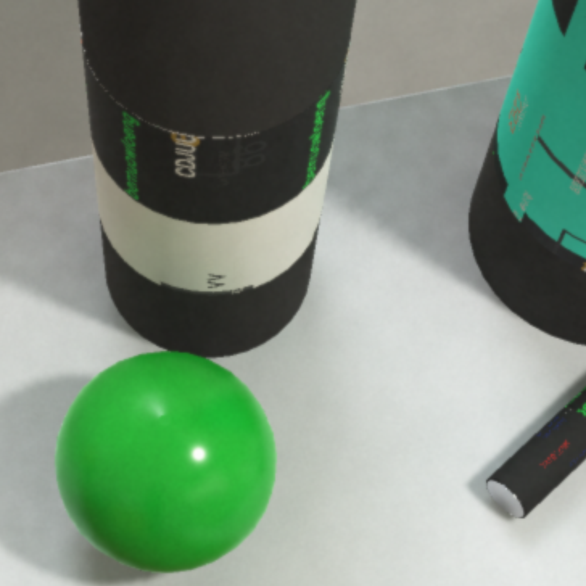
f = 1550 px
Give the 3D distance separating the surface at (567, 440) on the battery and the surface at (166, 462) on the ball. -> 11.6 centimeters
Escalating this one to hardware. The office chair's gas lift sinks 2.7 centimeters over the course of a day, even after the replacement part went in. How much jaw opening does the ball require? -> 5.5 centimeters
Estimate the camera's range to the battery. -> 41.3 centimeters
